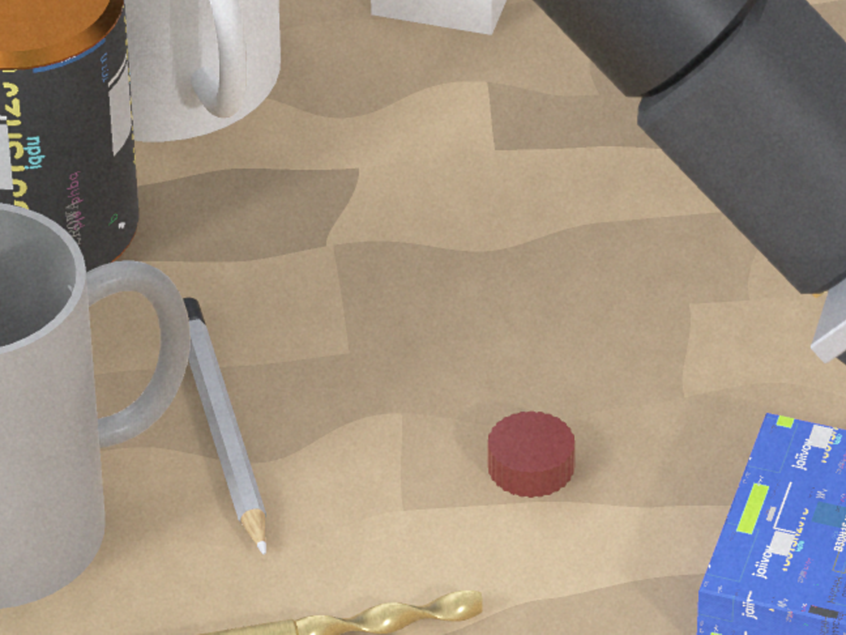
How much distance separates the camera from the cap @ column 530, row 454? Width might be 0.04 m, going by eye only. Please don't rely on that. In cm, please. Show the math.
Physical size ≈ 3.0 cm
Opposite edges: (487, 454), (575, 454)
Apparent size = 575 - 487 = 88 px
Focal length ≈ 4310 px
Distance from the camera = focal length · physical size / apparent size = 4310 · 3.0 / 88 = 146.9 cm
